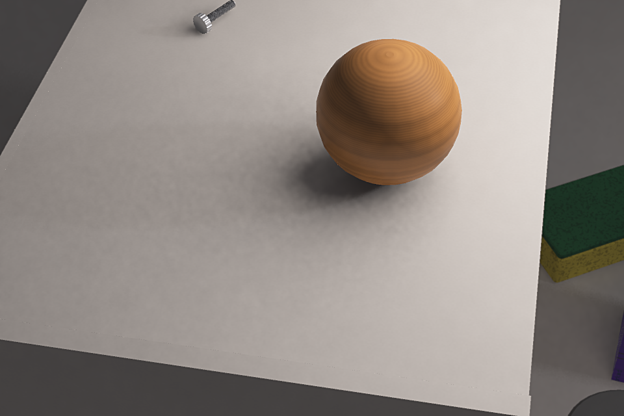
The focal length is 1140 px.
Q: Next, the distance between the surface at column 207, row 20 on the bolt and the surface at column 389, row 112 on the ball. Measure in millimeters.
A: 106
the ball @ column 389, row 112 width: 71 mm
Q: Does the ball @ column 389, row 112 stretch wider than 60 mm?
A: Yes
